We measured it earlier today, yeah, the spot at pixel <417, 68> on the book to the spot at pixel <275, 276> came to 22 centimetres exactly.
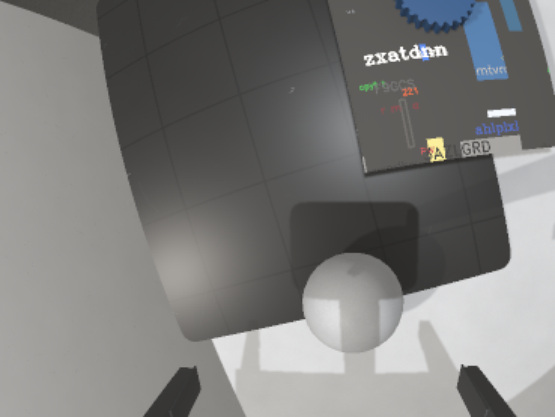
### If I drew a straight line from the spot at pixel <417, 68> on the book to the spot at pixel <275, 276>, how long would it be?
22 centimetres

